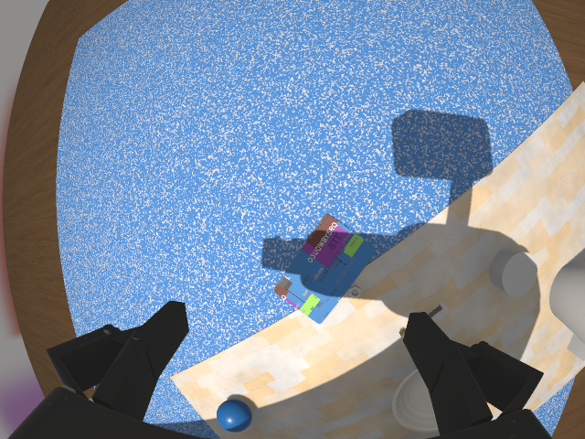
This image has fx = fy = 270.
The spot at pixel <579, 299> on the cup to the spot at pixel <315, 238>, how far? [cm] Somewhere around 24 cm.
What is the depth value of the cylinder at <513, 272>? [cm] 16 cm or so.
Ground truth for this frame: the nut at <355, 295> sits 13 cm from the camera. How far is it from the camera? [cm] It's 13 cm.
